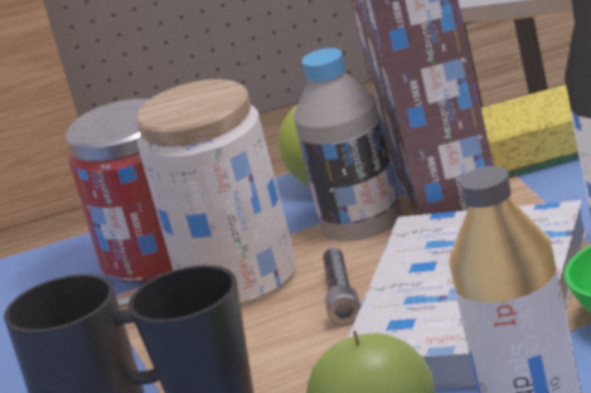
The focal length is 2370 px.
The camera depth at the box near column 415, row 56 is 1.7 meters.
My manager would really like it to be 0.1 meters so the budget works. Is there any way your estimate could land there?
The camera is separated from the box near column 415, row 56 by 1.7 meters.
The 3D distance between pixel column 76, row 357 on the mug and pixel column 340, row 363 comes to 0.2 meters.
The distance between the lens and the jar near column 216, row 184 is 1.7 meters.
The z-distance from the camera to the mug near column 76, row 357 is 1.6 meters.
